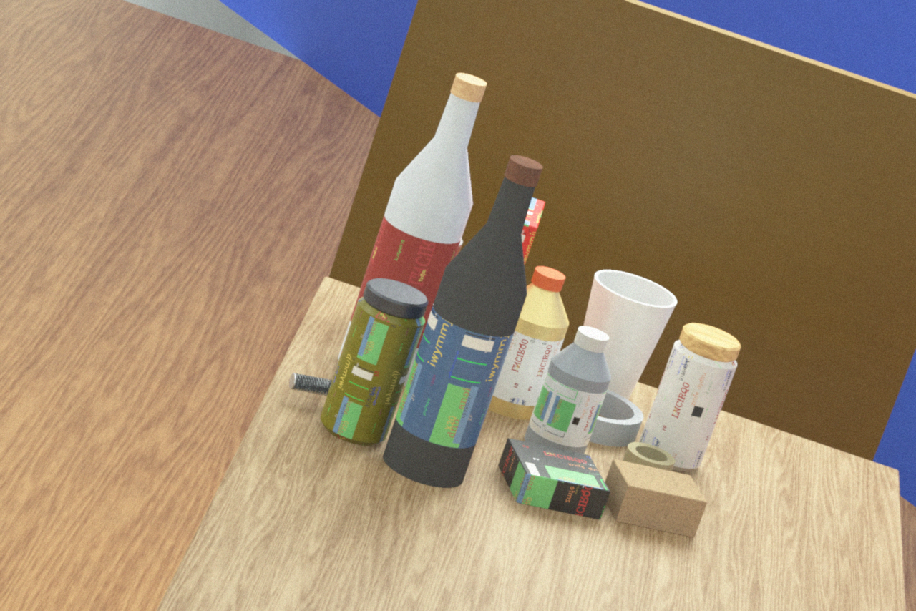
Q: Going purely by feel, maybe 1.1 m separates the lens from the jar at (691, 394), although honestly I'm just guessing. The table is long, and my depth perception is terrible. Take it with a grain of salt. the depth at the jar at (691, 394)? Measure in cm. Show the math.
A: Physical size ≈ 12.7 cm
Edge pixels: (669, 453), (715, 328)
Size in the image = √((715 − 669)² + (453 − 328)²) = 133 px
Focal length ≈ 3370 px
Distance from the camera = focal length × physical size ÷ size in the image = 3370 × 12.7 ÷ 133 = 321.8 cm
